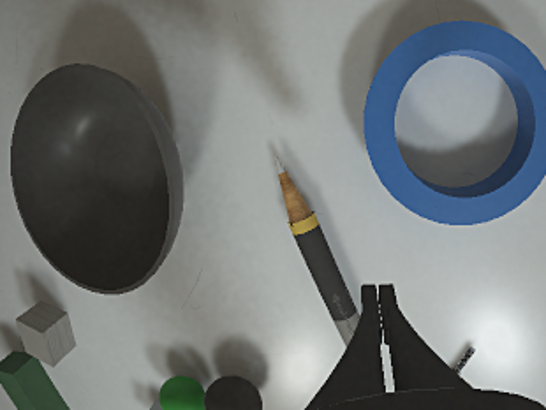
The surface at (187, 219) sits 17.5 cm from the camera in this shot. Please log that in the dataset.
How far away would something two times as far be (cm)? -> 35 cm
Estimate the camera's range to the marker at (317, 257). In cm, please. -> 15.2 cm
